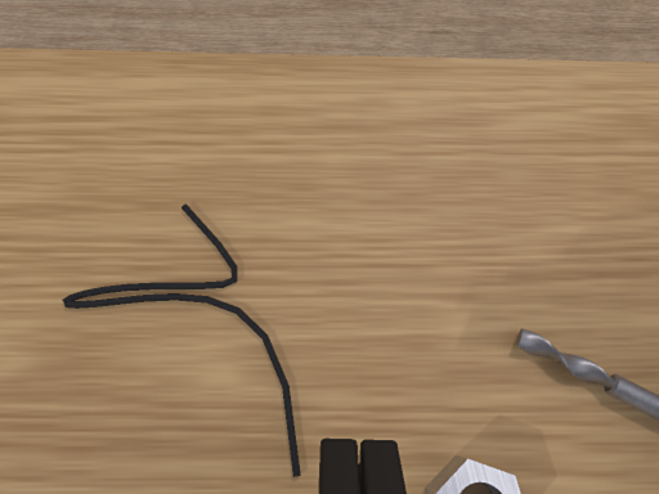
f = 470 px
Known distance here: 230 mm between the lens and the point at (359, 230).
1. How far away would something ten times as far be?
2300 mm.
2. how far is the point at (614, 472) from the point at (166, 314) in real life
206 mm.
